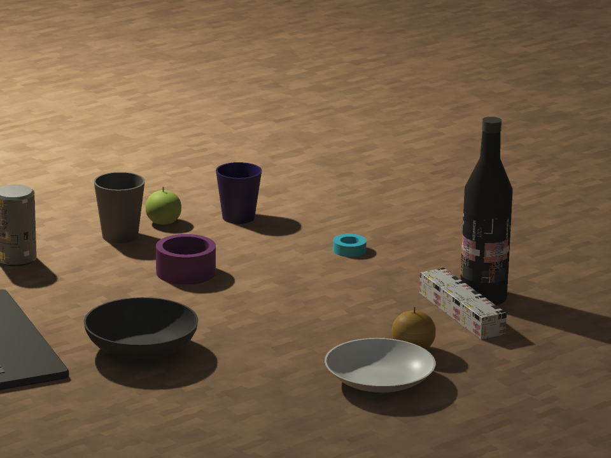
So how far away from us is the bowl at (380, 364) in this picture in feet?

11 feet

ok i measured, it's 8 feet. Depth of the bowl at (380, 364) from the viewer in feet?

8 feet

